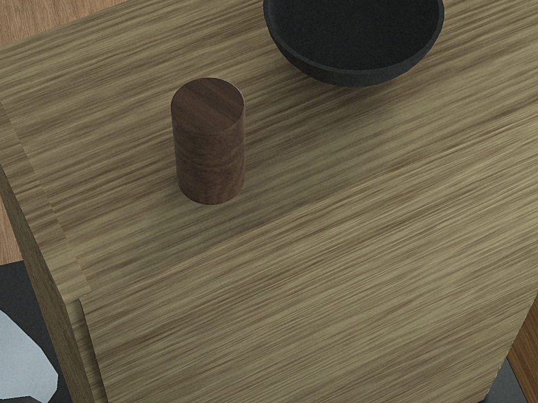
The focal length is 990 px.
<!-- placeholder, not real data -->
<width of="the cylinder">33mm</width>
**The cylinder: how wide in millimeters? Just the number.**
37

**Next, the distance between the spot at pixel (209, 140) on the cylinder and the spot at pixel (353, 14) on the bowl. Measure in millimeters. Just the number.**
176

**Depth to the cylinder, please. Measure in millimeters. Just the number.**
505

